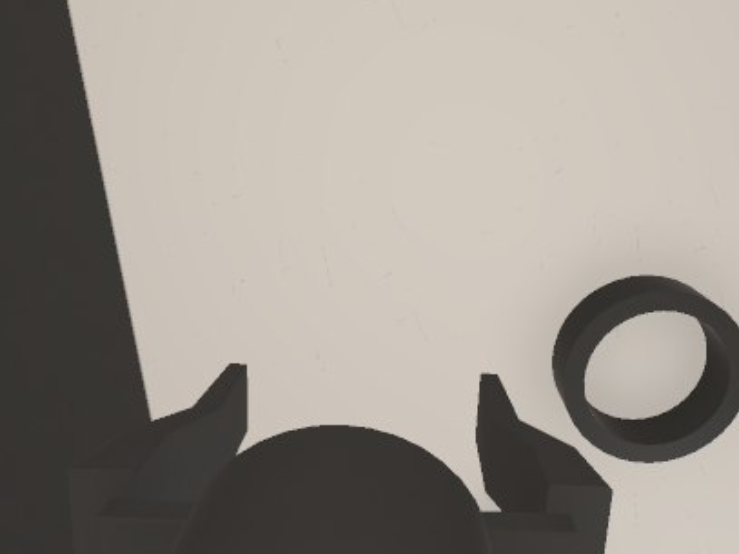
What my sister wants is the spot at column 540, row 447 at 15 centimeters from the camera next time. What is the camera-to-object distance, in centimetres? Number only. 13.2
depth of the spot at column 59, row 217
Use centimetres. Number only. 116.6
